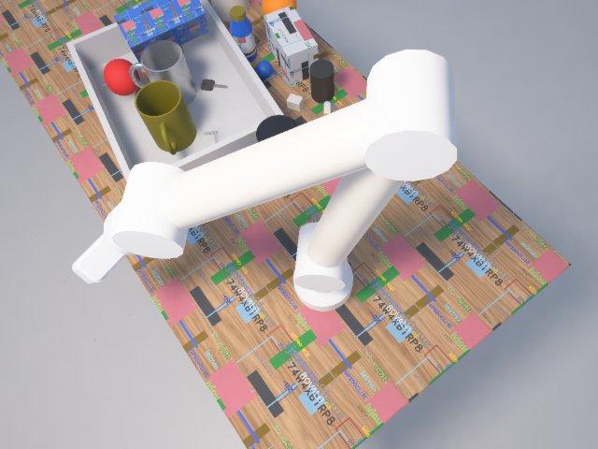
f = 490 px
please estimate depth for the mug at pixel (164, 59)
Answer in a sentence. The range from the camera to the mug at pixel (164, 59) is 978mm.
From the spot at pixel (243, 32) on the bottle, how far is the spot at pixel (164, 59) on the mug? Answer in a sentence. As the crow flies, the spot at pixel (243, 32) on the bottle to the spot at pixel (164, 59) on the mug is 165mm.
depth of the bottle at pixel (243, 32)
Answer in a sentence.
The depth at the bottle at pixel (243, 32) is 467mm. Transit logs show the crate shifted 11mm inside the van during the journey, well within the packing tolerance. Seen from the camera, the bottle at pixel (243, 32) lies at a depth of 467mm.
